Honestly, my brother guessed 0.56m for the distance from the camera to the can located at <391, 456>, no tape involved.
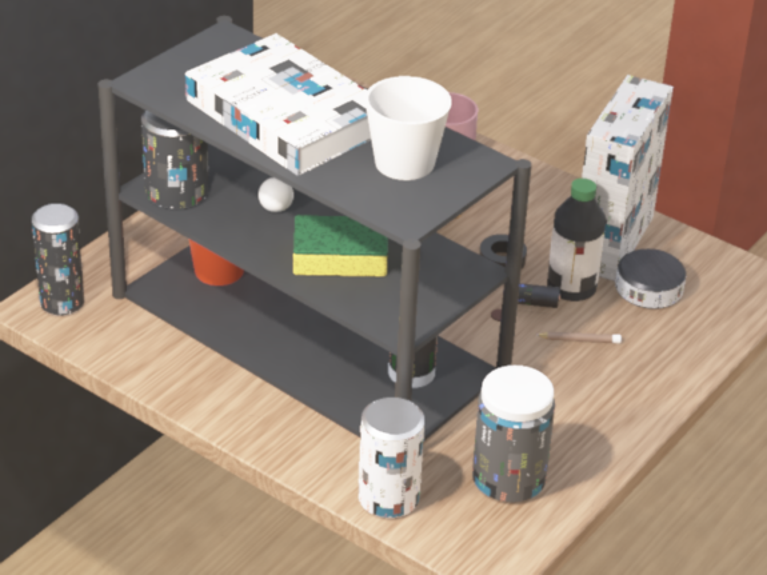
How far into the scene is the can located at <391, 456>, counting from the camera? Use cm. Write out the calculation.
Actual span ≈ 13.1 cm
Opposite edges: (389, 517), (393, 398)
Span in pixels = √((393 - 389)² + (517 - 398)²) = 119 px
Focal length ≈ 1900 px
Depth = focal length · actual span / span in pixels = 1900 · 13.1 / 119 = 209.2 cm
